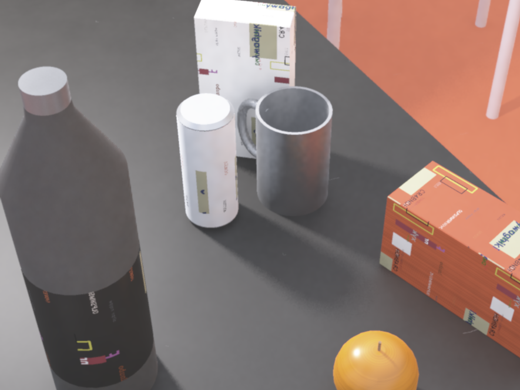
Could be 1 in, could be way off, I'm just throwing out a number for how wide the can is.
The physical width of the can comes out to 2 in.
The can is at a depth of 33.4 in.
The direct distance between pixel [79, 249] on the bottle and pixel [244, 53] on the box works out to 13.4 in.
